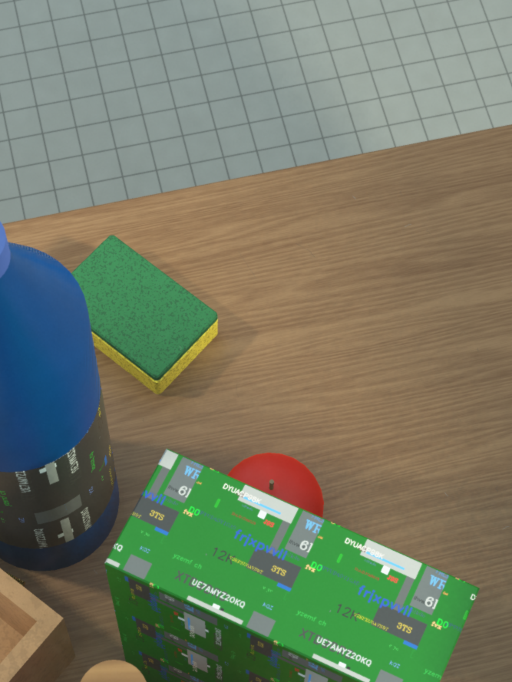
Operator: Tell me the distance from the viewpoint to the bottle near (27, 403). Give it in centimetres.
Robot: 74.5cm
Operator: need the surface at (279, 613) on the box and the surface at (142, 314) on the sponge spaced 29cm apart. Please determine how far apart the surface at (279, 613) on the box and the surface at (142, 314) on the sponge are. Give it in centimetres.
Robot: 30.5cm
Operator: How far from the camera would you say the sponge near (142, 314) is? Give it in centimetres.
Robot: 99.6cm
